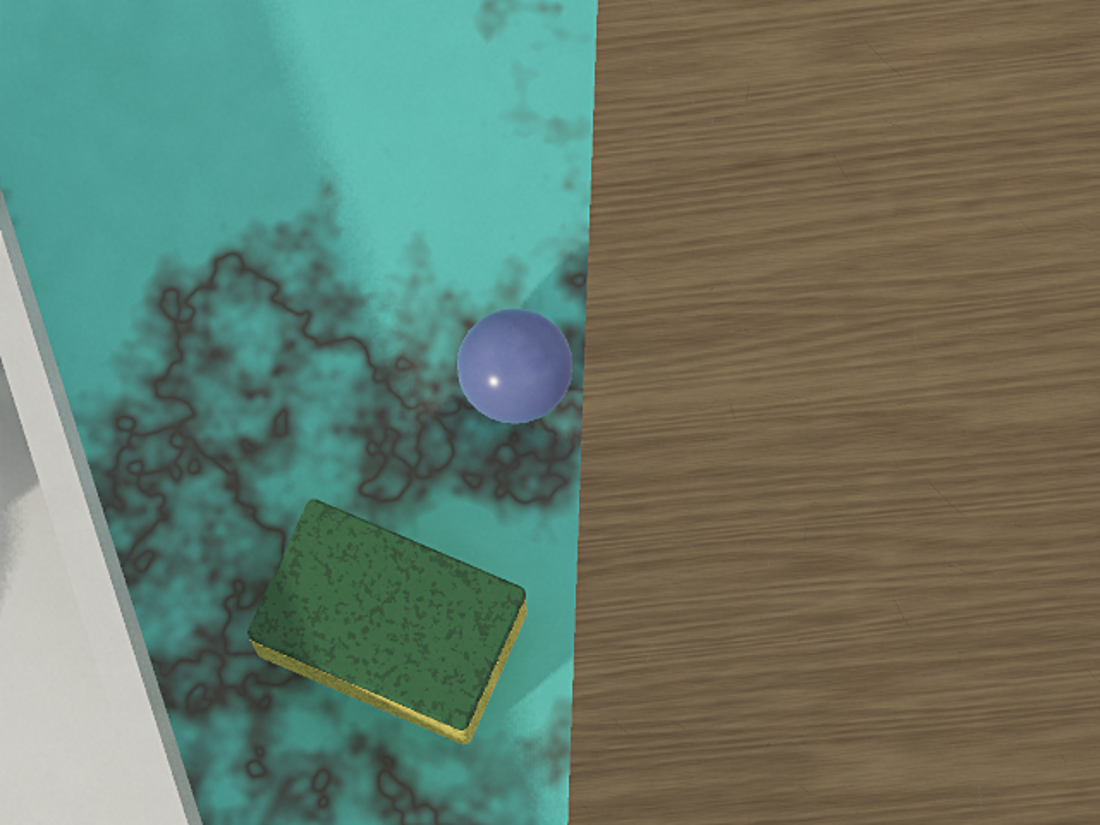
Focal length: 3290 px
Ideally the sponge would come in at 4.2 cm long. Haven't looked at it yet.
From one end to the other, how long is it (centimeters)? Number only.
8.8
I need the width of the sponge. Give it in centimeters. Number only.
5.9
